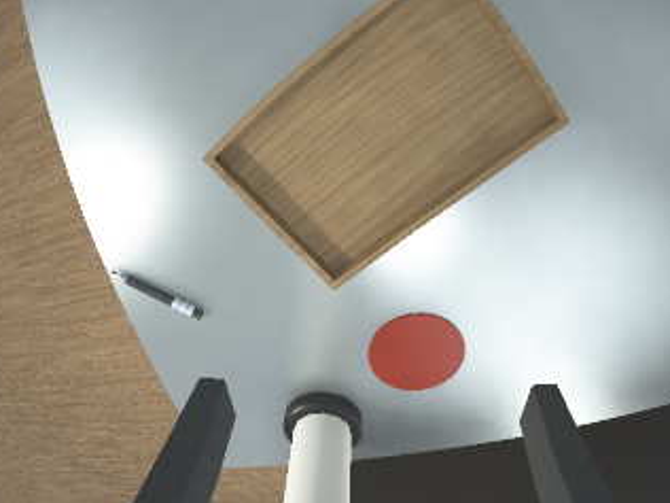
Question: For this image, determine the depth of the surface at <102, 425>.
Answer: Depth: 173.6 cm.

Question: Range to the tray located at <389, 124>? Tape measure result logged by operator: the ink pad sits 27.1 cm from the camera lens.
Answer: About 34.3 cm.

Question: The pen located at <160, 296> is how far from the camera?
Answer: Maybe 41.8 cm.

